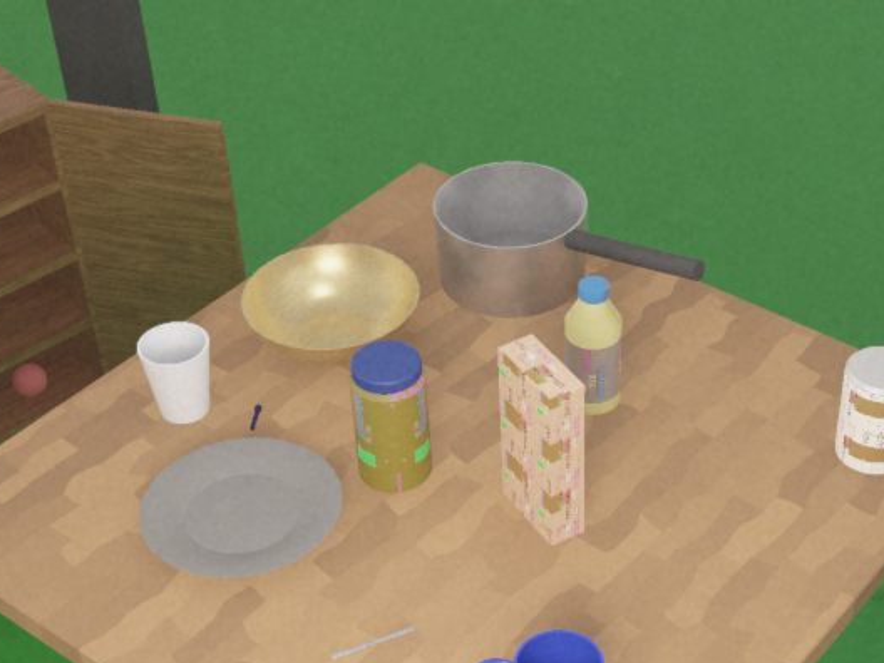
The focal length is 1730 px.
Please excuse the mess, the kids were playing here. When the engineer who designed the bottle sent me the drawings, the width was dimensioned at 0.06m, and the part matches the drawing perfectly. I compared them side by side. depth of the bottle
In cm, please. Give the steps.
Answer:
Real size ≈ 6.0 cm, as given
Opposite edges: (565, 345), (620, 345)
Size in the image = 620 − 565 = 55 px
Depth = focal length × real size ÷ size in the image = 1730 × 6.0 ÷ 55 = 188.7 cm
